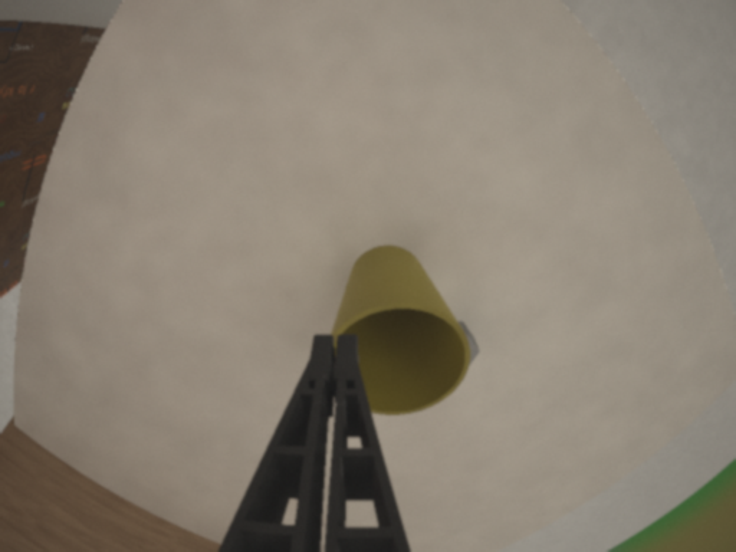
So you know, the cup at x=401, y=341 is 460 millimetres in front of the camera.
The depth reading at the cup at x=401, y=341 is 460 millimetres.
